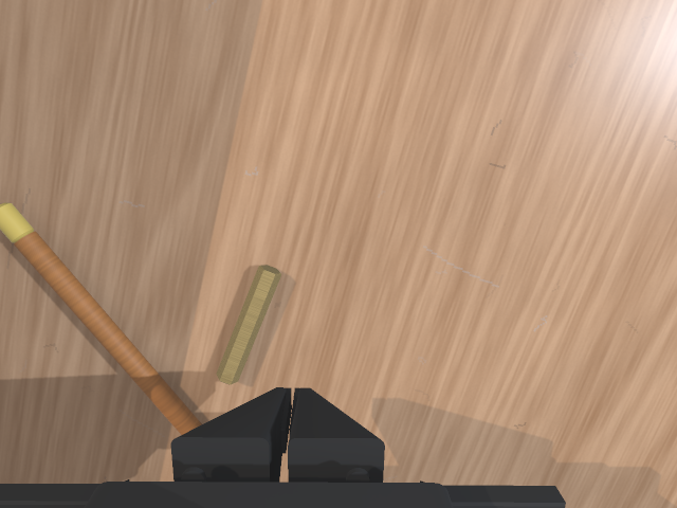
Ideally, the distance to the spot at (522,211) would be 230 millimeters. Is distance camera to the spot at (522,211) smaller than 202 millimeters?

Yes

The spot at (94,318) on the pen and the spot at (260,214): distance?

Roughly 70 millimeters.

